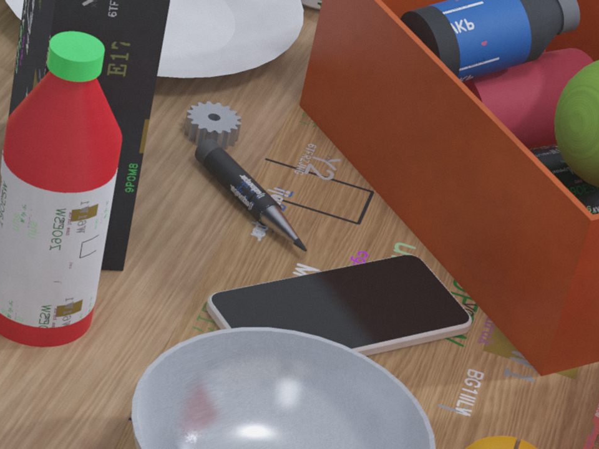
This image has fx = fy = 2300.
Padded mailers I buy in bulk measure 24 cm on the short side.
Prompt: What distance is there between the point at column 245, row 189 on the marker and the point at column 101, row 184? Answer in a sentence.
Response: The vector from the point at column 245, row 189 on the marker to the point at column 101, row 184 has a length of 21 cm.

